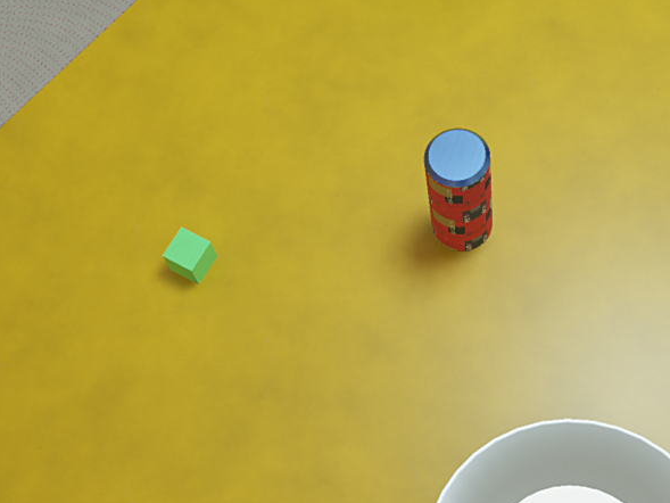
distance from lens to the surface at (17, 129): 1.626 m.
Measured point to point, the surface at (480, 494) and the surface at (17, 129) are 0.693 m apart.
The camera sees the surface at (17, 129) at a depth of 1.626 m.
